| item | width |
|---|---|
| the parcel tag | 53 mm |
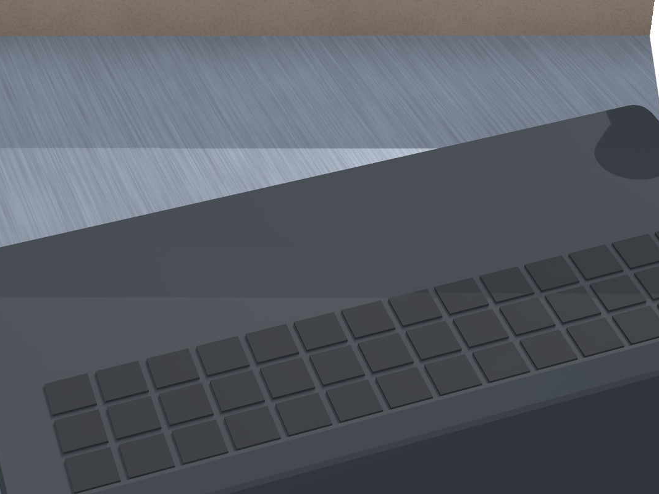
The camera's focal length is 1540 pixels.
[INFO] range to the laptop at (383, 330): 578 mm.
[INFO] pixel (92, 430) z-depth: 543 mm.
